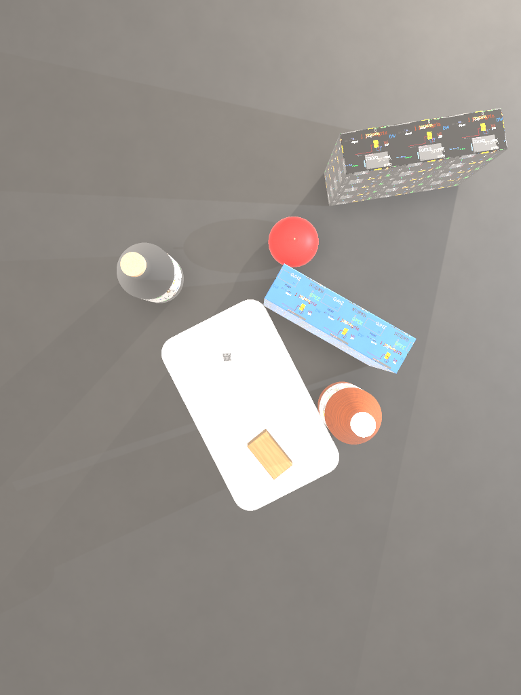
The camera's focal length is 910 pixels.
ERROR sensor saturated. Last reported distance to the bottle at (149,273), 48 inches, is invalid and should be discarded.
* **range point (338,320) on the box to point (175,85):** 20.6 inches
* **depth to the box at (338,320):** 44.5 inches
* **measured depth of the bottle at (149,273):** 46.4 inches
